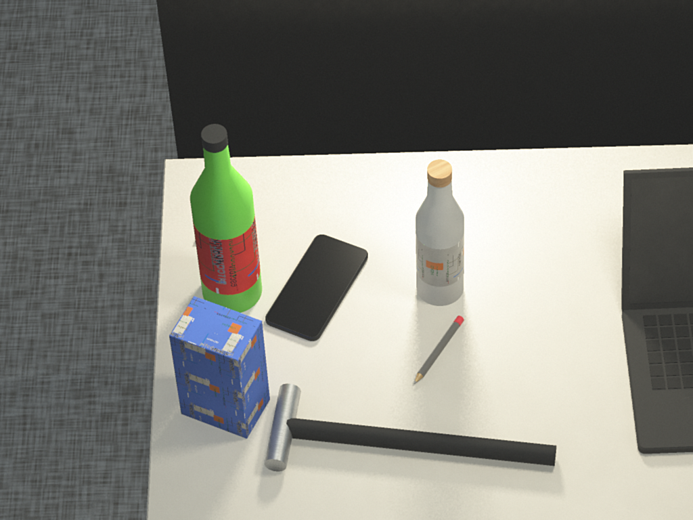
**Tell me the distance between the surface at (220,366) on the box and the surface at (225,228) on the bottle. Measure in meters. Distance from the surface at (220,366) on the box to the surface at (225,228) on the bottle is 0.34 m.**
0.34

